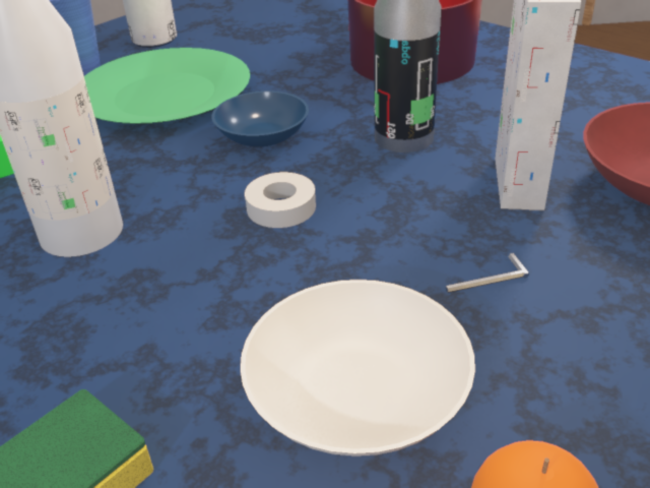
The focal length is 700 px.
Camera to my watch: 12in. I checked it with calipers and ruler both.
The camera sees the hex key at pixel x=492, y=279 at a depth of 22in.
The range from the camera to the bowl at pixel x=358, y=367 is 20in.
